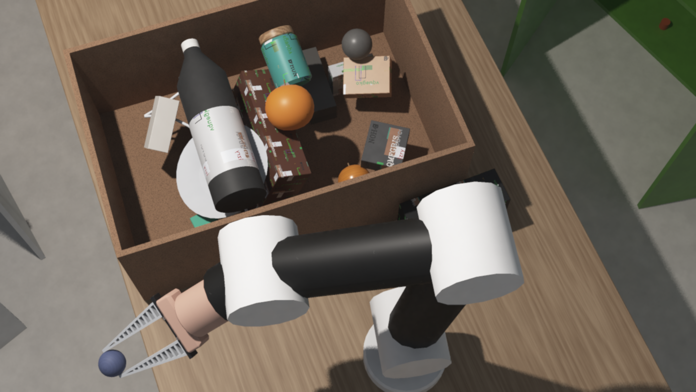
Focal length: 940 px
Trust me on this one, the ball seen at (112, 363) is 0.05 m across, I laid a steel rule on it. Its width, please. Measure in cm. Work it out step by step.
True size = 5.0 cm (from the question)
No estimate is needed, so the answer is 5.0 cm.
